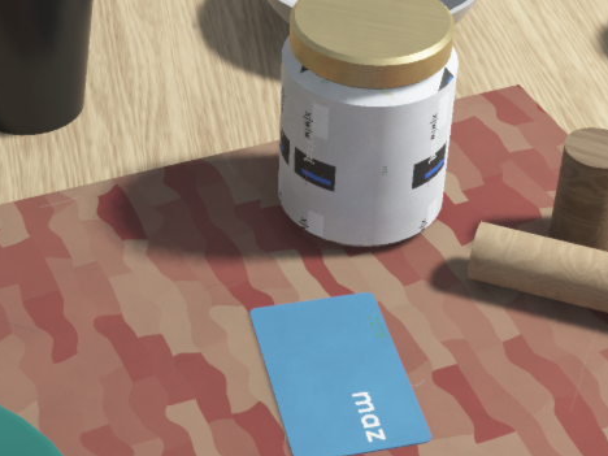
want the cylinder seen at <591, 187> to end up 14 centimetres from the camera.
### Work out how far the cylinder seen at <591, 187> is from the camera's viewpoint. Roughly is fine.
Approx. 60 centimetres.

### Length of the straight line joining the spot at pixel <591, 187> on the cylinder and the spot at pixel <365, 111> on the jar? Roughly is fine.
Approx. 11 centimetres.

